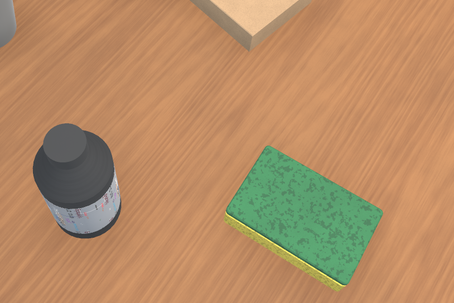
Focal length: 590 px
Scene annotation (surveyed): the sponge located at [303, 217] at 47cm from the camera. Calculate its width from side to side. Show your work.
Distance ≈ 47.0 cm (your figure)
Endpoints: (280, 256), (328, 179)
Span in pixels = sqrt((328 - 280)^2 + (256 - 179)^2) = 91 px
Physical span = distance * span in pixels / focal length = 47.0 * 91 / 590 = 7.2 cm
